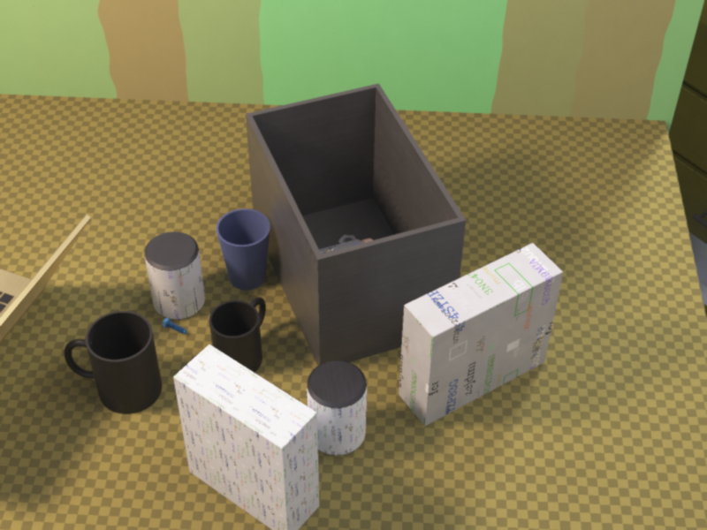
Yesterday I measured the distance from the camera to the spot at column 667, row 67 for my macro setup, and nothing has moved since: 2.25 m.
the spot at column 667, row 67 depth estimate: 2.25 m
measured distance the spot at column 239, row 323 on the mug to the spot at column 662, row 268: 0.76 m
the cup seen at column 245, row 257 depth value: 1.94 m
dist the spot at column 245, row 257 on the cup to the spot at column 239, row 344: 0.18 m
